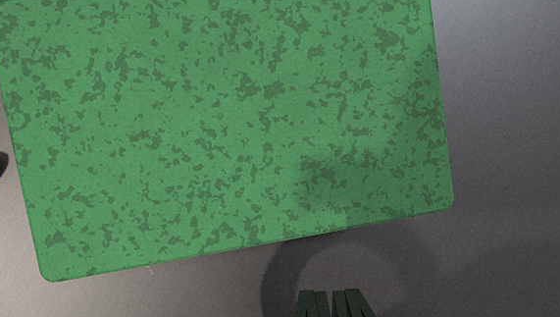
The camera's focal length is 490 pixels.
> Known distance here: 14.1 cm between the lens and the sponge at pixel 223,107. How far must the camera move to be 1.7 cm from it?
That comes to 12.4 cm.
